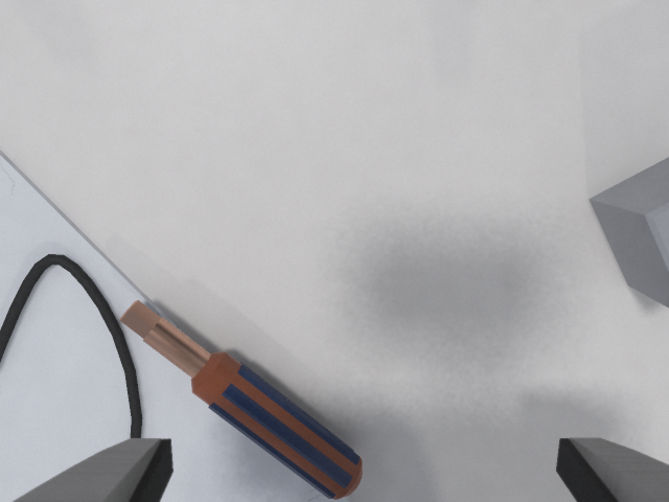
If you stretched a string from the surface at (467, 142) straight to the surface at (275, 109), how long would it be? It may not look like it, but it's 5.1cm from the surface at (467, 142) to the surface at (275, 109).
5.1cm
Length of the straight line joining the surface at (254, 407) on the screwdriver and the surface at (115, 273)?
5.3cm
